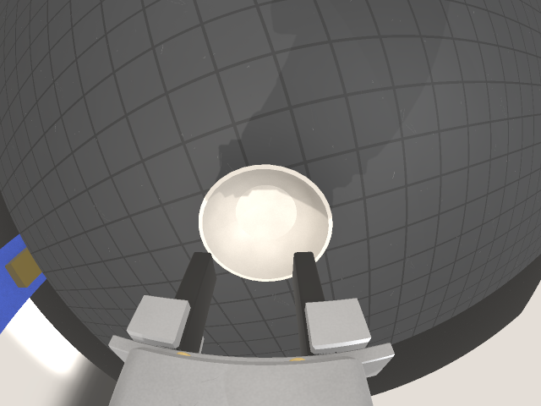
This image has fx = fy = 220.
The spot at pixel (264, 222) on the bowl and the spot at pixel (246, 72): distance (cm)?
12.3cm
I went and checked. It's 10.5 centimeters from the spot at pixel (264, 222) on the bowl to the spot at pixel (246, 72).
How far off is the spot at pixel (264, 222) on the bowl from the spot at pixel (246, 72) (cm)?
10.5cm
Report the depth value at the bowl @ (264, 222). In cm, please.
16.2cm
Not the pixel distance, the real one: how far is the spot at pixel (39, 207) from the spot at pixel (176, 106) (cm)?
23.4cm
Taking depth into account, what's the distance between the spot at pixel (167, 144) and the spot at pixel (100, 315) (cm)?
30.1cm
